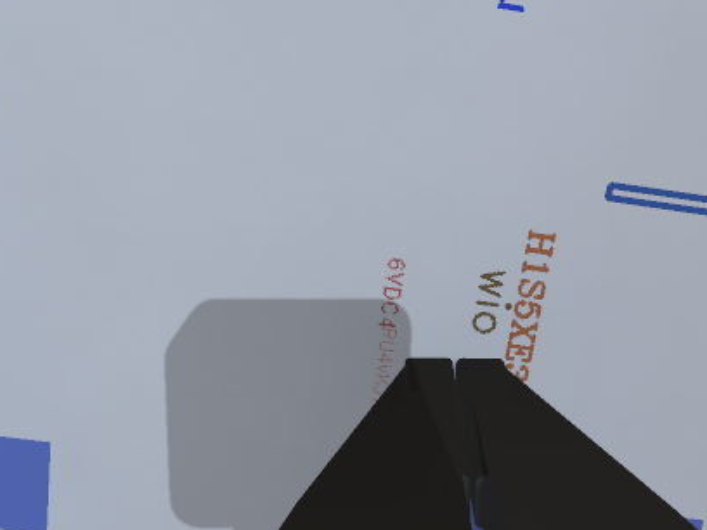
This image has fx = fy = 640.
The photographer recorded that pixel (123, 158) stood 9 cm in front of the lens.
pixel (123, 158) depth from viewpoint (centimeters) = 9
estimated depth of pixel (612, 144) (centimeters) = 8
